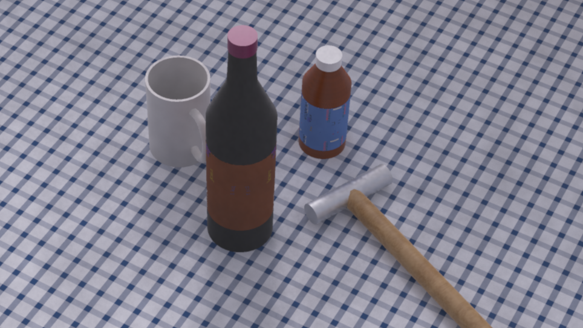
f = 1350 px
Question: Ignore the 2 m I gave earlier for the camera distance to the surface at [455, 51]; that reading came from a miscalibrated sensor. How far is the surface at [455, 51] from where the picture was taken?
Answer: 1.77 m.

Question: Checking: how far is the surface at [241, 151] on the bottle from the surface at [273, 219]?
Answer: 0.16 m.

